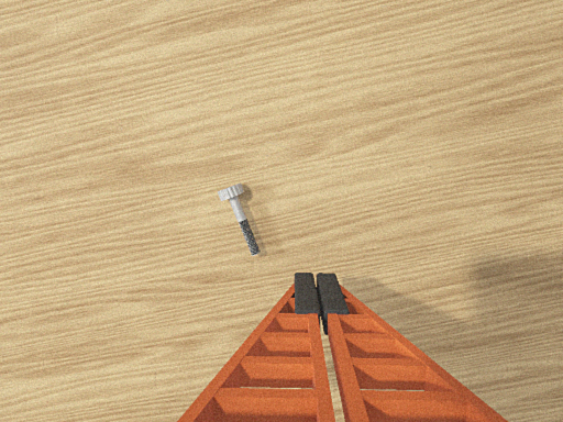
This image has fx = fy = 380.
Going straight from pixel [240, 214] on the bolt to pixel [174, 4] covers 101 mm.
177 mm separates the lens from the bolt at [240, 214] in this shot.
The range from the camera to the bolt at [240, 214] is 177 mm.
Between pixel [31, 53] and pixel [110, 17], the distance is 42 mm.
